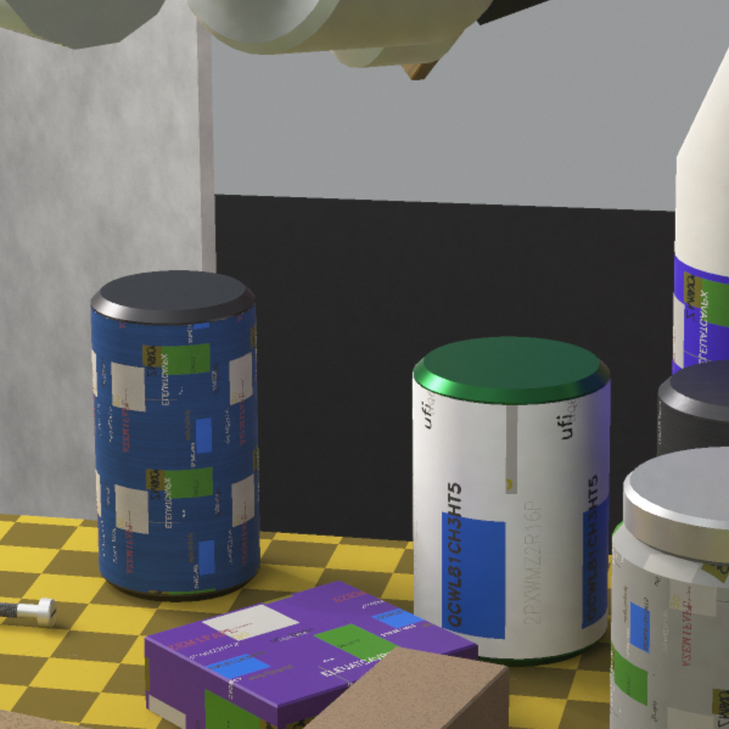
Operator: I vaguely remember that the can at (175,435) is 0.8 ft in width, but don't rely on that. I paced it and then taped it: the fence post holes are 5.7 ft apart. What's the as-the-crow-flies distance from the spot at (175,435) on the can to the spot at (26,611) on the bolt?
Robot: 0.3 ft.
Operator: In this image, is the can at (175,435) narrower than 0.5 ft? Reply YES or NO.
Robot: YES.
